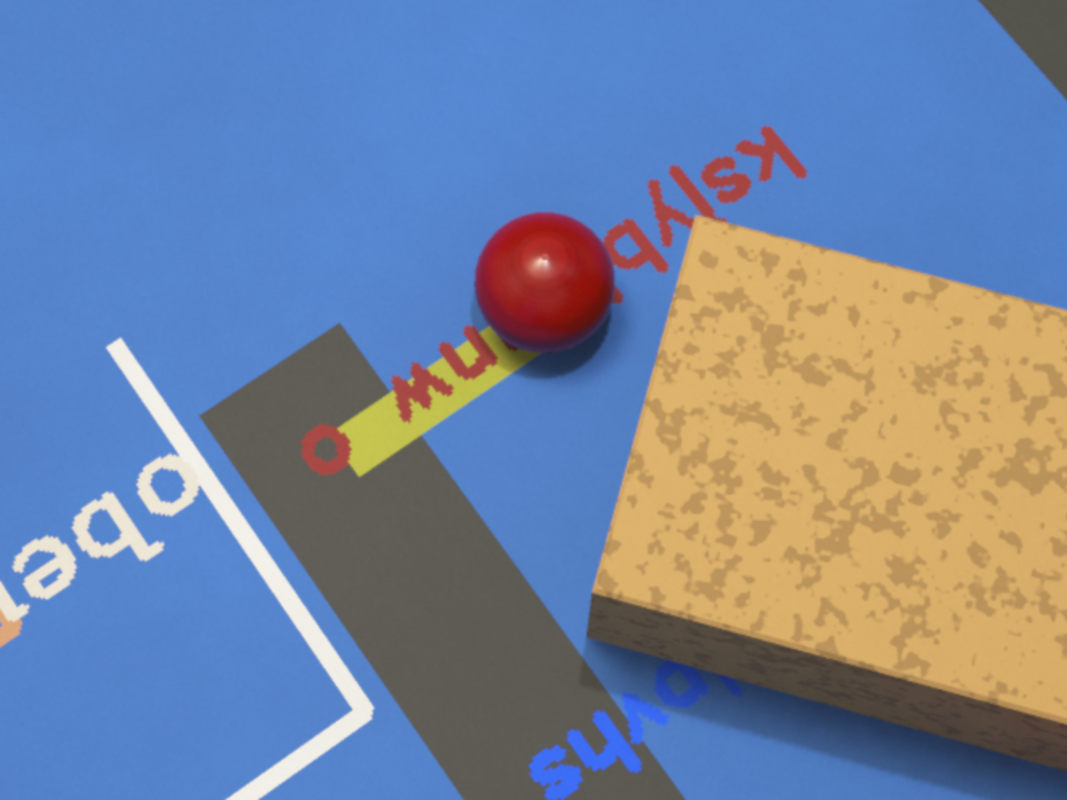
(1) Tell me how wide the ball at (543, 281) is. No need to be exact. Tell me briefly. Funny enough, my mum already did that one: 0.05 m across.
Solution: 0.05 m
